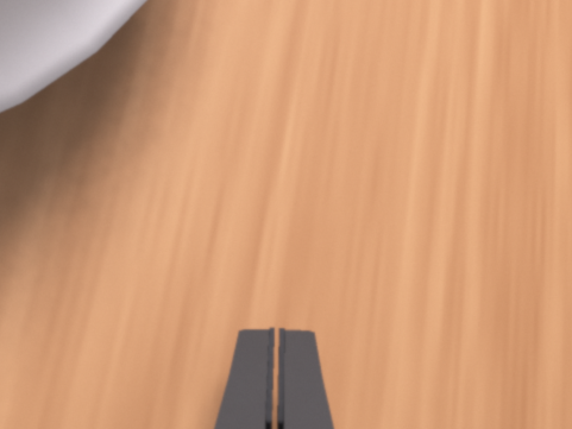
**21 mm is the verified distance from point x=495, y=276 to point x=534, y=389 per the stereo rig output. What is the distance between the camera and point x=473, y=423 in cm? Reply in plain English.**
14.3 centimeters.

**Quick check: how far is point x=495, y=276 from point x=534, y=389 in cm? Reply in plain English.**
I'll go with the given 2.1 centimeters.

